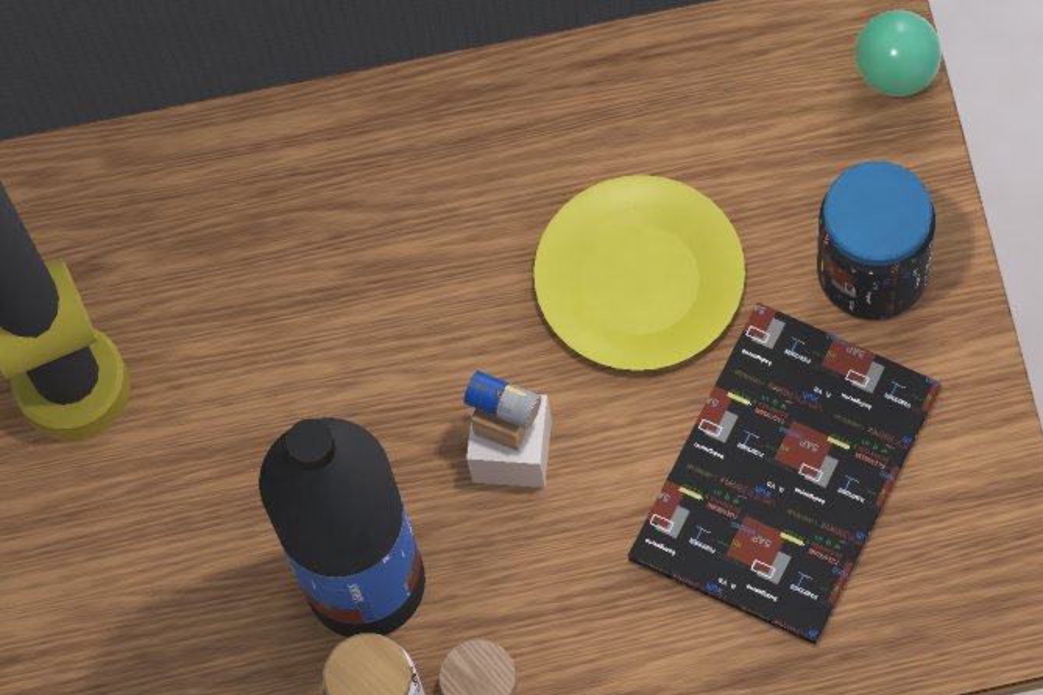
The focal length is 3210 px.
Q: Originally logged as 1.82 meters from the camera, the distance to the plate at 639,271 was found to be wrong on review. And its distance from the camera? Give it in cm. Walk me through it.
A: Physical size ≈ 15.7 cm
Opposite edges: (567, 344), (710, 201)
Size in pixels = √((710 - 567)² + (344 - 201)²) = 202 px
Depth = focal length × physical size / size in pixels = 3210 × 15.7 / 202 = 249.5 cm
